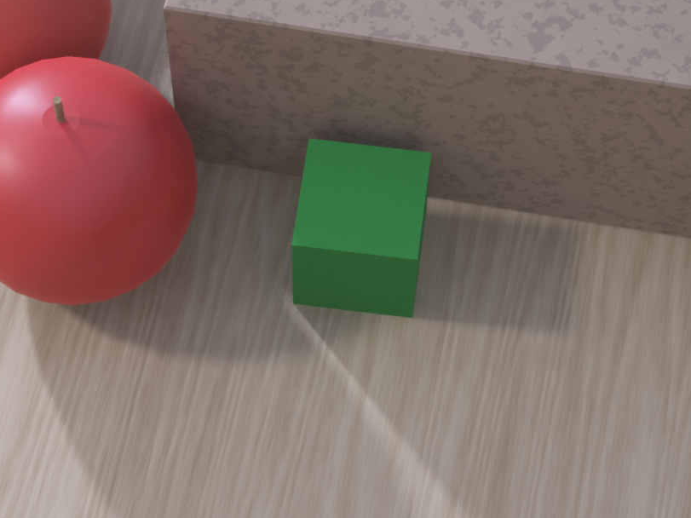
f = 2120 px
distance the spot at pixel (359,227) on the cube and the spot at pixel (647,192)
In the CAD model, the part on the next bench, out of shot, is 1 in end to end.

approximately 3.7 in

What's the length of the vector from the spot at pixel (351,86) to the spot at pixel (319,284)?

approximately 2.5 in

